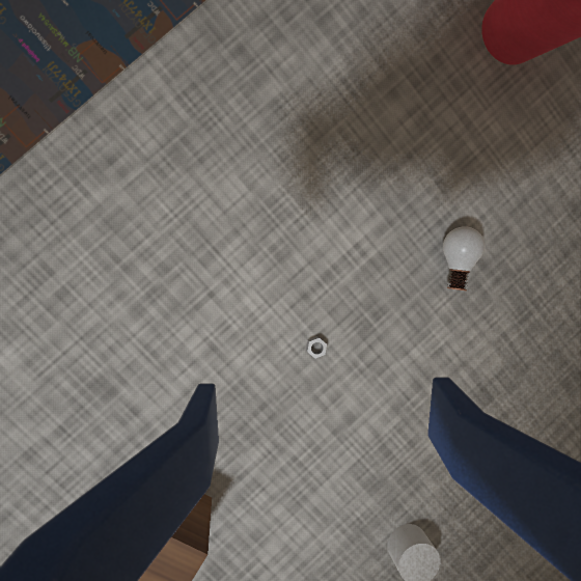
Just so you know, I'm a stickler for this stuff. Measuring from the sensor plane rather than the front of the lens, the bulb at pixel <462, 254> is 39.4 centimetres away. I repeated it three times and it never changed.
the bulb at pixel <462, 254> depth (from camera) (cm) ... 39.4
